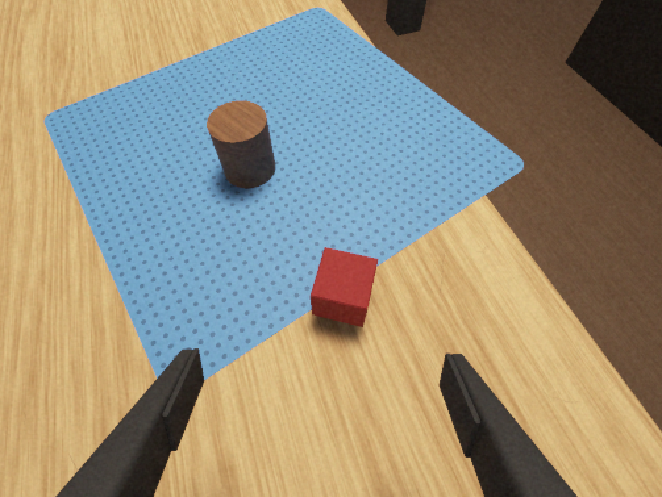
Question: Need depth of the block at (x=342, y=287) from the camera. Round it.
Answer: It's 22 centimeters away.

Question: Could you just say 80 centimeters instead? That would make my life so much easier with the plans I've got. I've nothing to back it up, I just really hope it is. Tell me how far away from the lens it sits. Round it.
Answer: The block at (x=342, y=287) sits about 22 centimeters away.

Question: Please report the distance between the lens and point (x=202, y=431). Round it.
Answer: It's about 21 centimeters away.

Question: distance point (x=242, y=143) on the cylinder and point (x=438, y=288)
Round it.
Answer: It comes to 17 centimeters.

